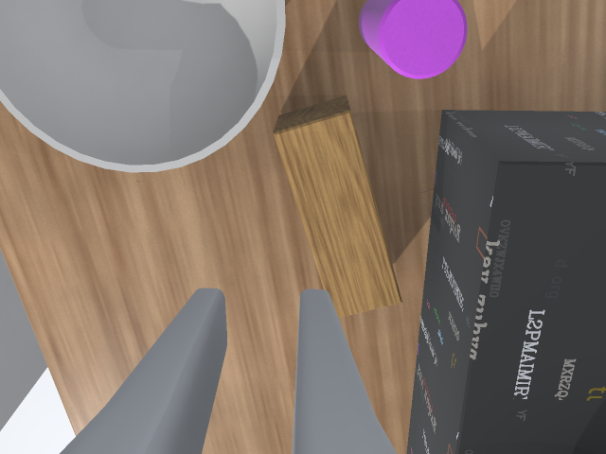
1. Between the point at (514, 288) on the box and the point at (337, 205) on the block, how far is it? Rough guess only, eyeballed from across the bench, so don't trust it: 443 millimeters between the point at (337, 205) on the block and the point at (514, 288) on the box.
Around 72 millimeters.
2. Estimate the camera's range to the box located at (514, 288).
Around 174 millimeters.
